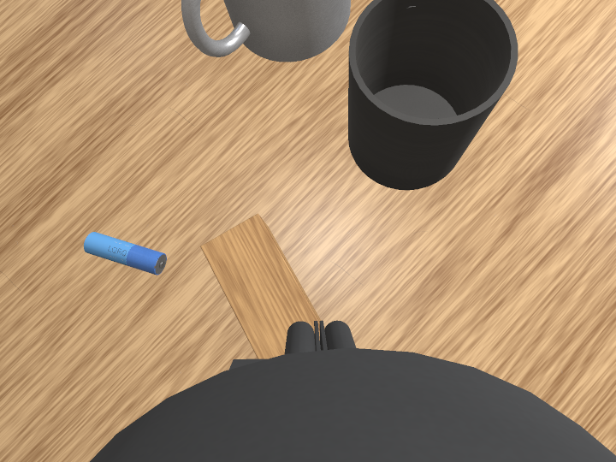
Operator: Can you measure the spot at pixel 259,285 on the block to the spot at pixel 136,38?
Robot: Roughly 21.4 centimetres in a straight line.
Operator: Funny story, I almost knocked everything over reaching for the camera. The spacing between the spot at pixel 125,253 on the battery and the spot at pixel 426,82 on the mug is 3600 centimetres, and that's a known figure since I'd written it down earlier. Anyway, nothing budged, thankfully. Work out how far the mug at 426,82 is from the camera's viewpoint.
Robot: Roughly 28.3 centimetres from the viewpoint.
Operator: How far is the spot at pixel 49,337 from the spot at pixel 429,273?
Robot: Approximately 24.2 centimetres.
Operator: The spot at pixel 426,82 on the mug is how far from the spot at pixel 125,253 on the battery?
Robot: About 21.9 centimetres, going by the photo. Is 3600 centimetres a typo?
